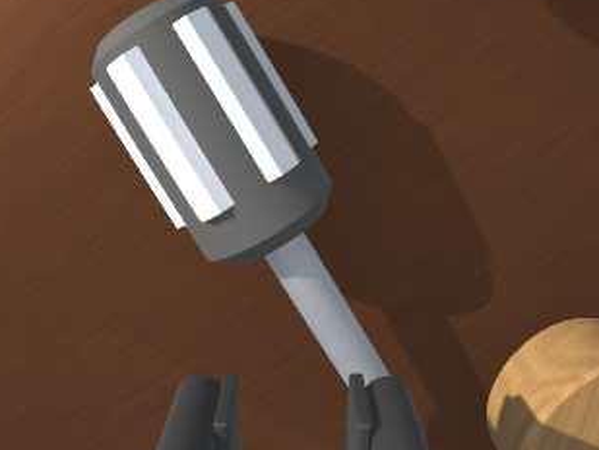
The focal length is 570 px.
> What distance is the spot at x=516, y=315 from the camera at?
11.9 cm
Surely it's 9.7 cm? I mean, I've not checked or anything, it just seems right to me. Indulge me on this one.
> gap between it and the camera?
11.9 cm
